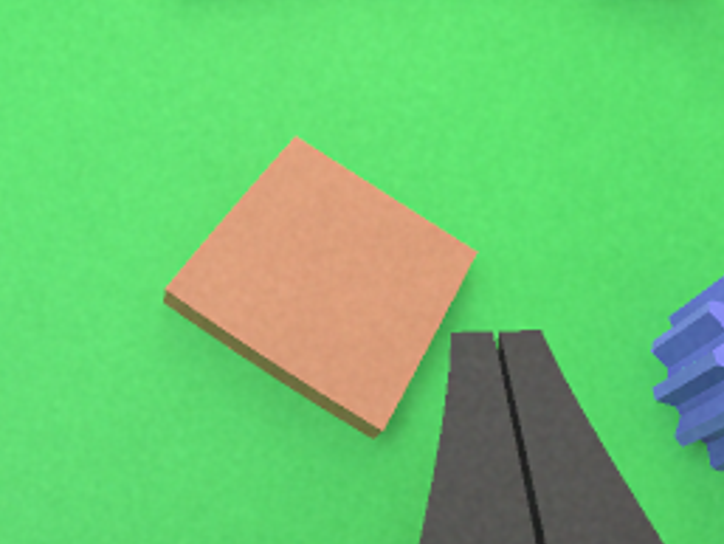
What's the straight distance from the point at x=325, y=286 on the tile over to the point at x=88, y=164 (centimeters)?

Approx. 6 cm

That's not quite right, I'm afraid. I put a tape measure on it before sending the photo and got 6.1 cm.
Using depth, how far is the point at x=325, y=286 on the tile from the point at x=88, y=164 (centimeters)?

6.1 cm

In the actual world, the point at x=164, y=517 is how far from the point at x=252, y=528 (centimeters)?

Approx. 1.6 cm

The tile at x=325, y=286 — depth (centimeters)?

Approx. 14.9 cm

